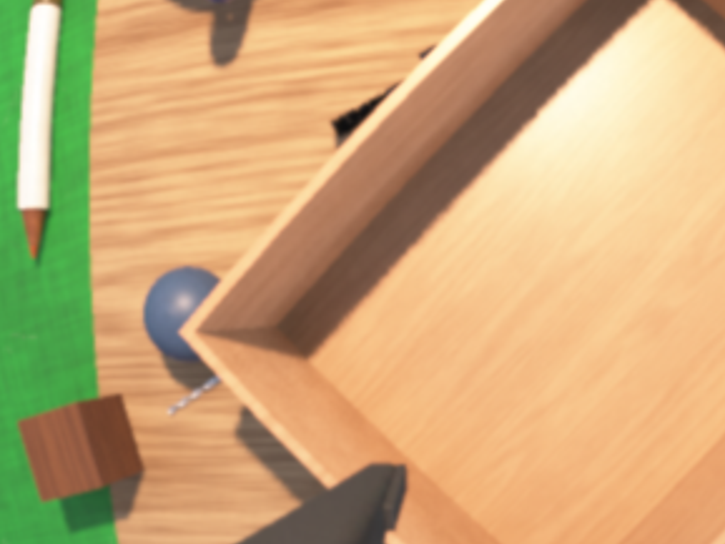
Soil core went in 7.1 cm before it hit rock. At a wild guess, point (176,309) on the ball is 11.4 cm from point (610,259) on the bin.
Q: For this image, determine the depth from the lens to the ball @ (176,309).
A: 32.3 cm
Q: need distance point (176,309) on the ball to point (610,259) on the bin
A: 18.6 cm
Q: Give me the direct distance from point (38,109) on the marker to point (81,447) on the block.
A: 17.3 cm
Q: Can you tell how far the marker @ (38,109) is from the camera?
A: 38 cm
